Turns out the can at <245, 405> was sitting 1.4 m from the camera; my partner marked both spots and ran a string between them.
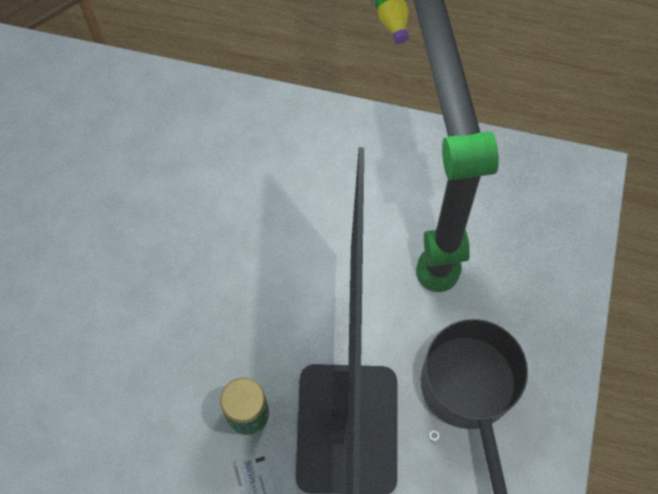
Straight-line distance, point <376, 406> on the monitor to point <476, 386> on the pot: 0.2 m.
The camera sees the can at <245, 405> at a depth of 1.4 m.
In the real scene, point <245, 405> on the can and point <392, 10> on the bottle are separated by 0.8 m, point to point.
